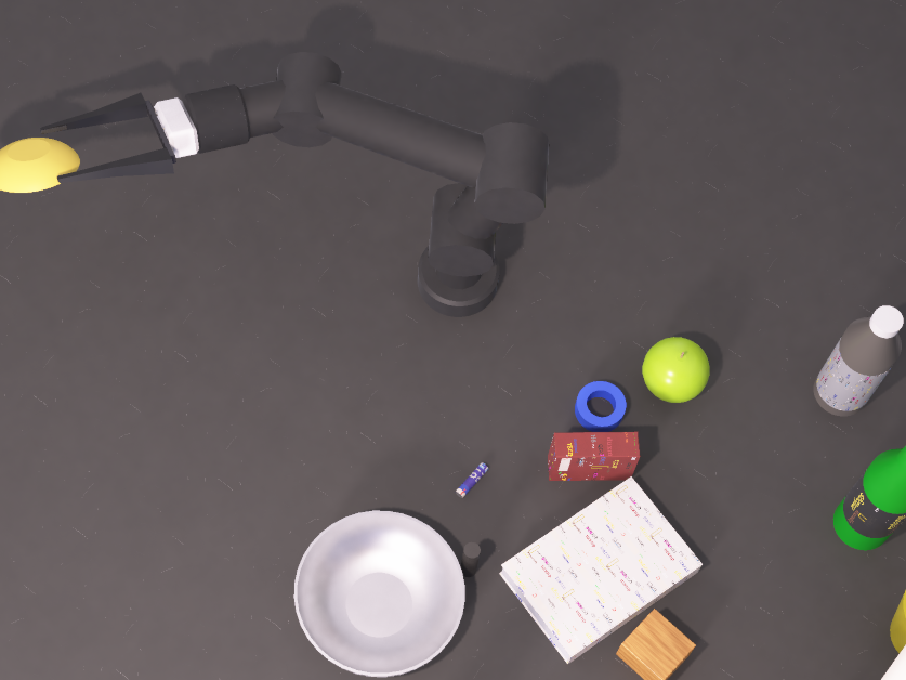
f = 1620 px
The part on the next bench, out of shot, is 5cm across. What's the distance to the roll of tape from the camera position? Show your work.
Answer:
Physical span ~ 5.4 cm
Edge pixels: (575, 406), (625, 406)
Span in the image = 625 - 575 = 50 px
Distance = focal length * physical span / span in the image = 1620 * 5.4 / 50 = 175.0 cm
